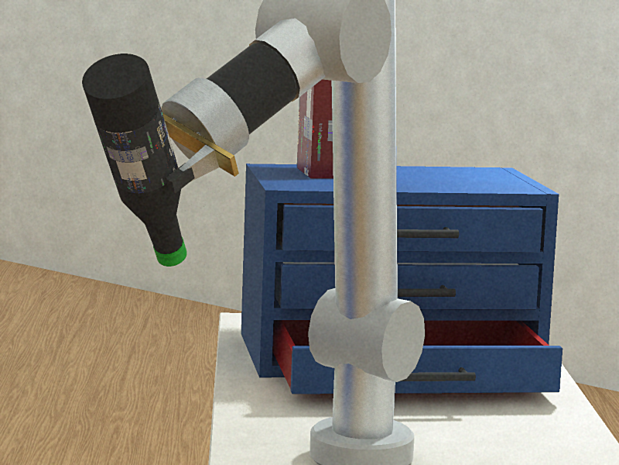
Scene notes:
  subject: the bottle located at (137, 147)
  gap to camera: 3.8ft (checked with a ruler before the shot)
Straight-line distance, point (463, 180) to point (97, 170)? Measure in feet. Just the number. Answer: 9.8
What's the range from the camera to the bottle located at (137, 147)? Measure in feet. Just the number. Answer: 3.8
